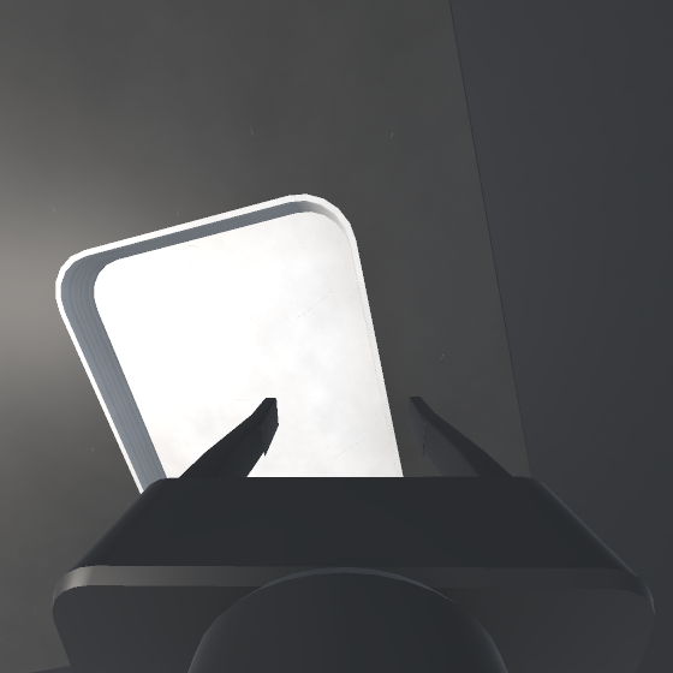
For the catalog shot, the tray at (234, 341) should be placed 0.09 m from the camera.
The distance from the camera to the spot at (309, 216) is 0.18 m.
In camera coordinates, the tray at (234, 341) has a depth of 0.2 m.
